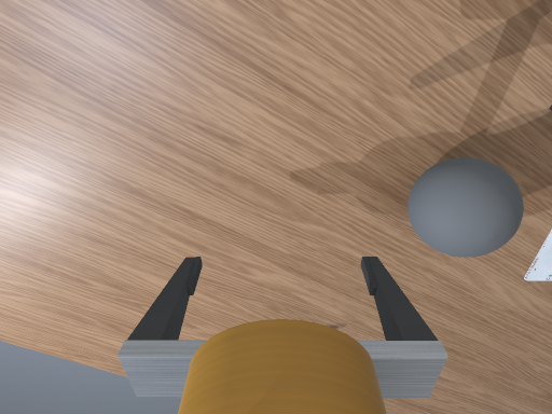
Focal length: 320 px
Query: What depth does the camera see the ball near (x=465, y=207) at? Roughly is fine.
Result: approximately 0.18 metres
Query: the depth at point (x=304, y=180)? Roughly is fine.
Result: approximately 0.24 metres
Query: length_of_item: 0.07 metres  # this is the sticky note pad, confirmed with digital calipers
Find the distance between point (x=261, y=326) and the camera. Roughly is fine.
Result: approximately 0.08 metres
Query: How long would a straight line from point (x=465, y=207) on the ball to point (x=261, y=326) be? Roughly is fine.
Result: approximately 0.15 metres
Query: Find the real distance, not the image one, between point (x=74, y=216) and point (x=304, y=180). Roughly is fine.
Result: approximately 0.18 metres
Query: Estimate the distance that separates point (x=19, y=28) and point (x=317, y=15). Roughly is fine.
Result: approximately 0.17 metres
